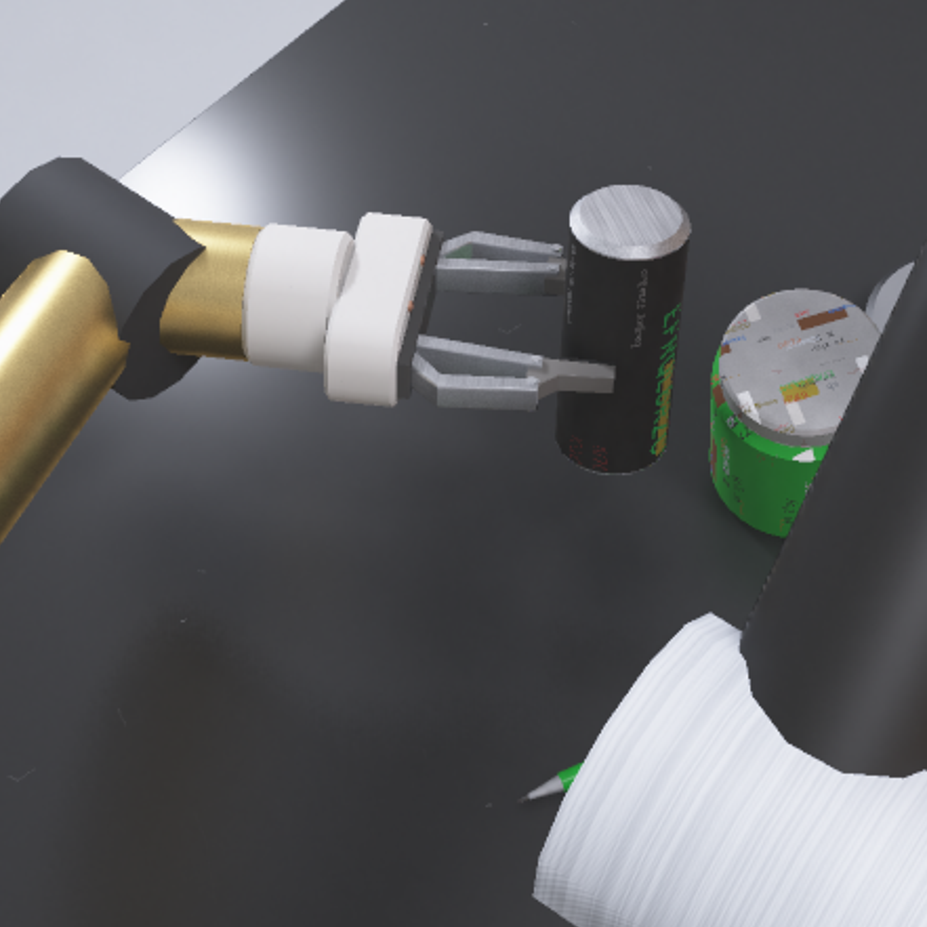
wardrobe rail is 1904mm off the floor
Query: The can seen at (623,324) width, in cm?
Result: Around 5.1 cm, I'd say.
